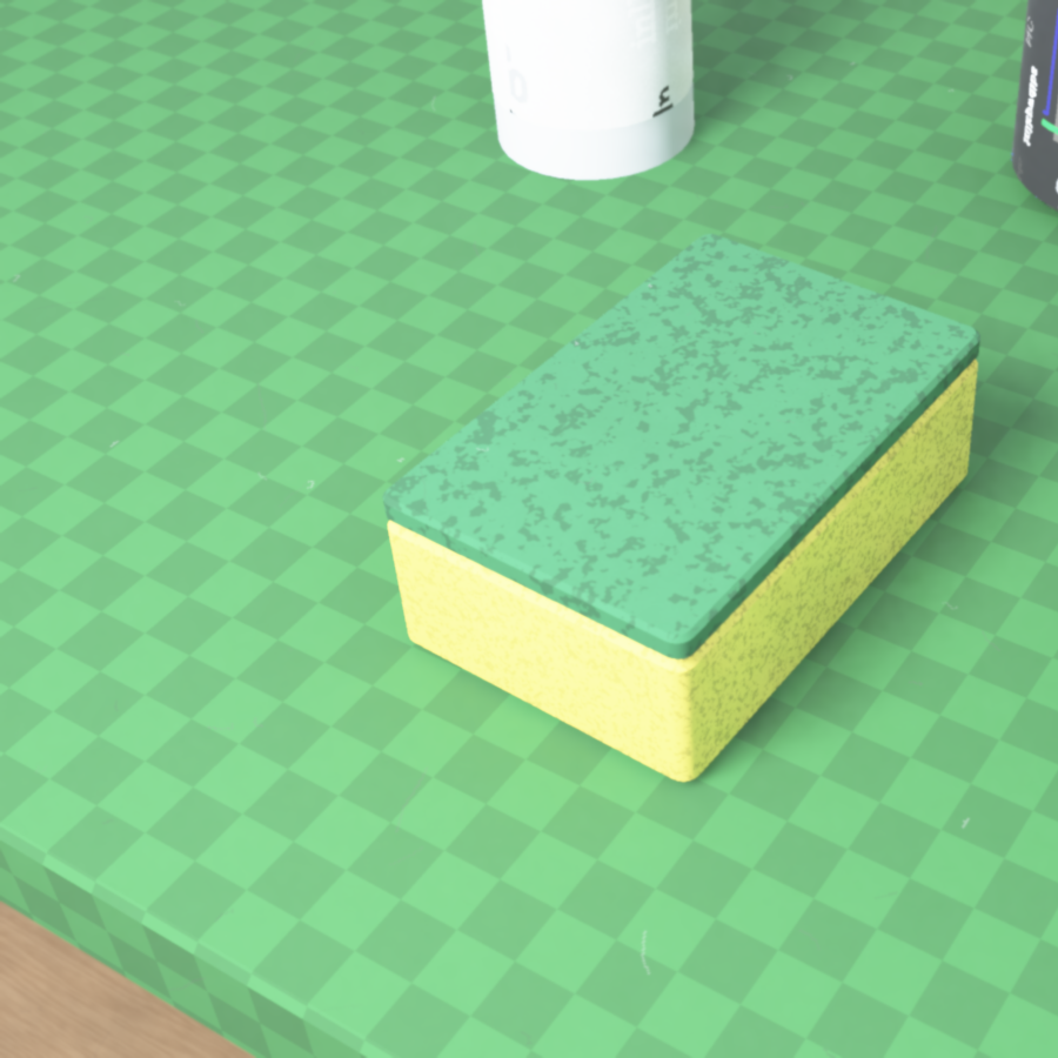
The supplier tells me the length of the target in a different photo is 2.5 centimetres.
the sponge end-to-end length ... 11.3 centimetres
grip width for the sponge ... 7.7 centimetres
